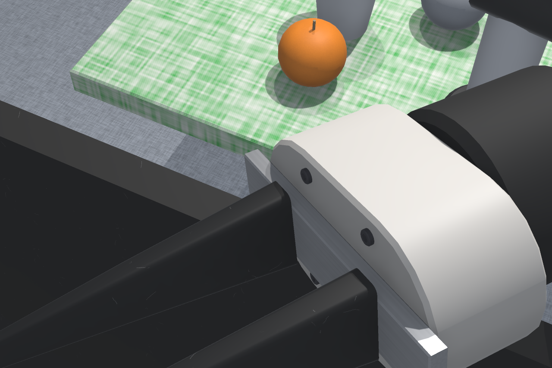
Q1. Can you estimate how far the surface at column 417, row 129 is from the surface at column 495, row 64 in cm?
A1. 39.6

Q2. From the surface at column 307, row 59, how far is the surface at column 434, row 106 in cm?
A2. 46.9

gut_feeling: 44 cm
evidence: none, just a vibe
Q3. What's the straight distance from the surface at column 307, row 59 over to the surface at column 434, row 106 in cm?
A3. 46.9

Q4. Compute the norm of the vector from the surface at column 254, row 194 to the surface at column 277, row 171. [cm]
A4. 1.8

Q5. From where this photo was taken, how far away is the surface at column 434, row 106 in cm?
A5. 25.4

